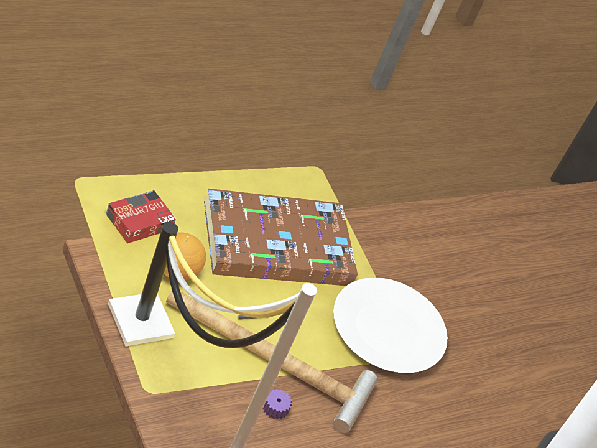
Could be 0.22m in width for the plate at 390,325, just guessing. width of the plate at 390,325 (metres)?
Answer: 0.19m
